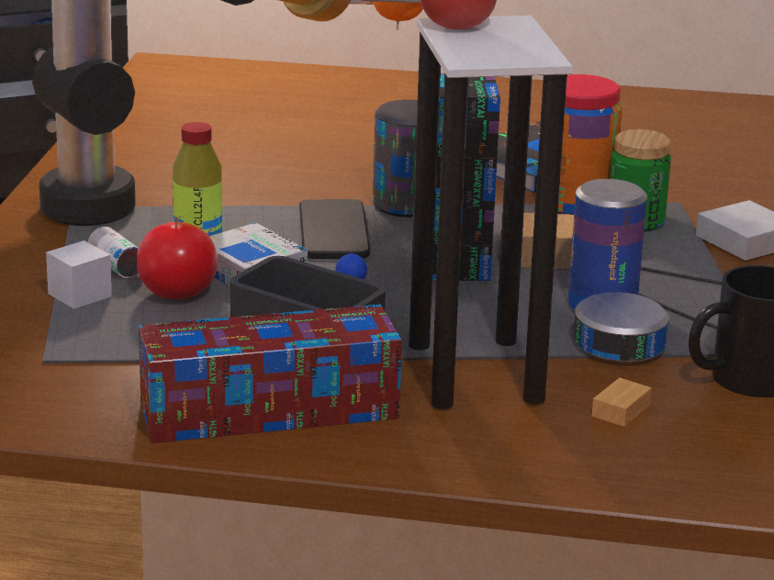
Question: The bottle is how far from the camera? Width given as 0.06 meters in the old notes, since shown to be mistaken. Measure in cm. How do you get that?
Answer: Actual size ≈ 4.8 cm
Edges: (173, 178), (221, 178)
Size in the image = 221 − 173 = 48 px
Focal length ≈ 1870 px
Distance from the camera = focal length × actual size / size in the image = 1870 × 4.8 / 48 = 187.0 cm
